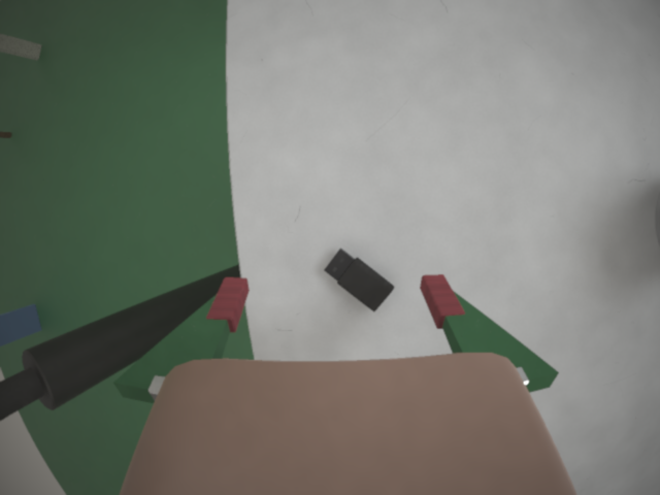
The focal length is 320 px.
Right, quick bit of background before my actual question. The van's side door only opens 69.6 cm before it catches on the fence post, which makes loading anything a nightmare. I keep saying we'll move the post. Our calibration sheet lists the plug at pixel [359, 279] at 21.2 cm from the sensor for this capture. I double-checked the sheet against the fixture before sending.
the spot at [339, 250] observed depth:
21.5 cm
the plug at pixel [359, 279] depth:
21.2 cm
